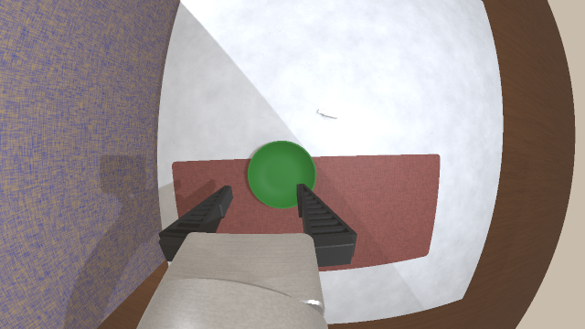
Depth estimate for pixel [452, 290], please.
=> ~19.3 inches
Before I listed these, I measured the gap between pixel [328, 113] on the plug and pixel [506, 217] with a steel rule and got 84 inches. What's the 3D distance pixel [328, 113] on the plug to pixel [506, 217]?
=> 84 inches
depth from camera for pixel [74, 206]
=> ~12.5 inches
